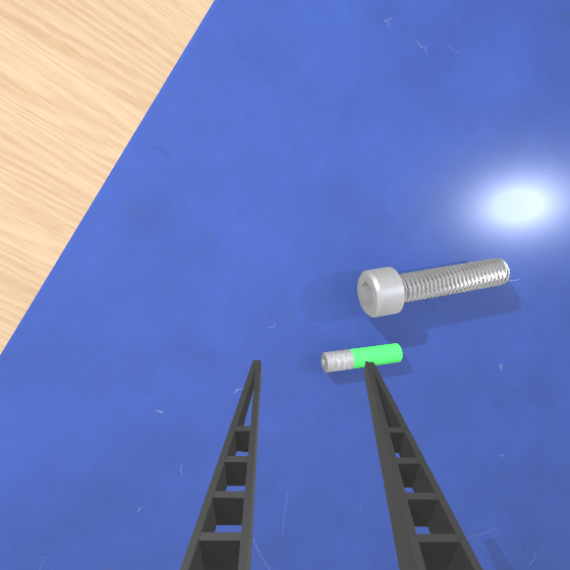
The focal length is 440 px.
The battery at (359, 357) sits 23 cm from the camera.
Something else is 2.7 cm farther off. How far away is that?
25.7 cm
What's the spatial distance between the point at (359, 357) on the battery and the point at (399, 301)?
approx. 3.7 cm
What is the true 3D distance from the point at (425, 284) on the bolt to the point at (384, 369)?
approx. 5.5 cm
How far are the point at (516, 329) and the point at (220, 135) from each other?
approx. 21.1 cm
